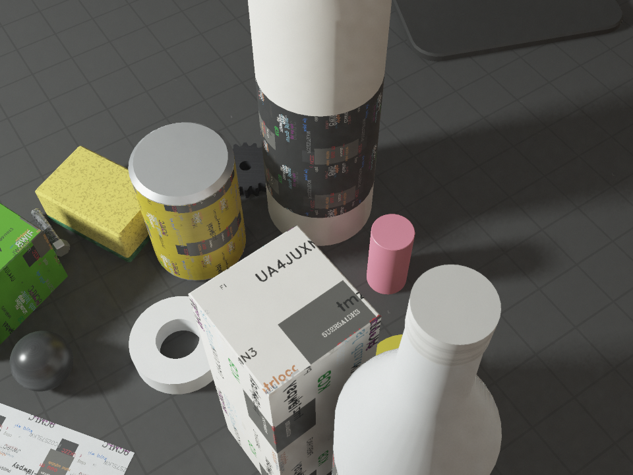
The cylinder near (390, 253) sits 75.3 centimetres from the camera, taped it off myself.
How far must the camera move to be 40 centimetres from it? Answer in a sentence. That would be 35.3 centimetres.
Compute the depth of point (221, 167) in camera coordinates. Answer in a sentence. The camera sees point (221, 167) at a depth of 72.6 centimetres.
